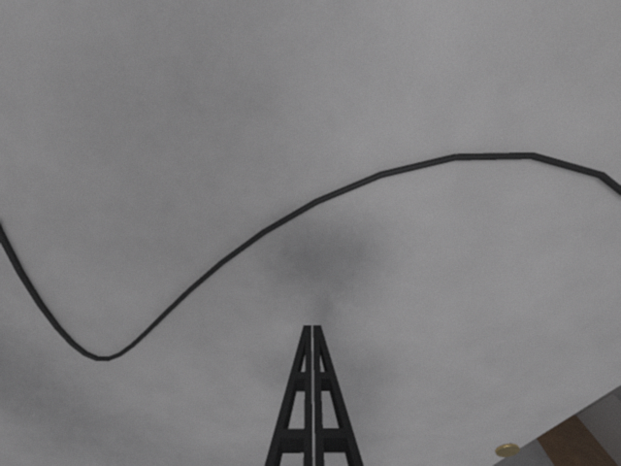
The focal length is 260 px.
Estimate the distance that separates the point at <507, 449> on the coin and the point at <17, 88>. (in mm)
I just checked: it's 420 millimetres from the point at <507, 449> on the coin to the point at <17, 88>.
420 millimetres.
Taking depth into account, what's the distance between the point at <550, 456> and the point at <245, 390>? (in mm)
Roughly 2442 millimetres.
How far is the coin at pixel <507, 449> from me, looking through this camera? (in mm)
Roughly 244 millimetres.
